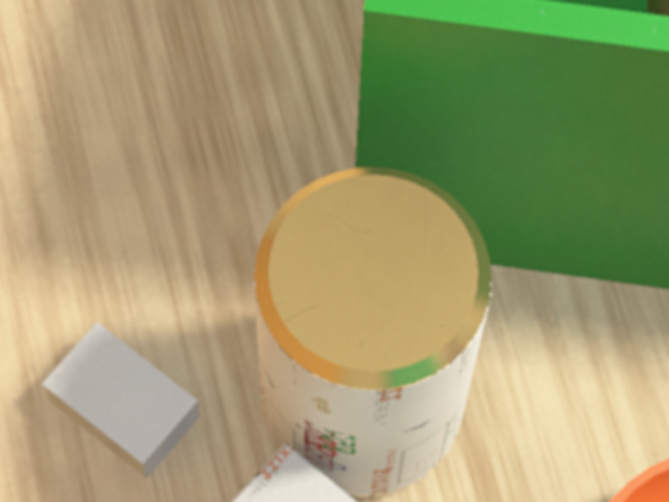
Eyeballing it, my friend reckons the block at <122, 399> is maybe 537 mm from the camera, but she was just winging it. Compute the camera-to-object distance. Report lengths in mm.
696 mm
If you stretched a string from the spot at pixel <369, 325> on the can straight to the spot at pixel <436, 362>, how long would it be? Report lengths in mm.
21 mm
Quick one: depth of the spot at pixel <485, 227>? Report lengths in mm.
703 mm
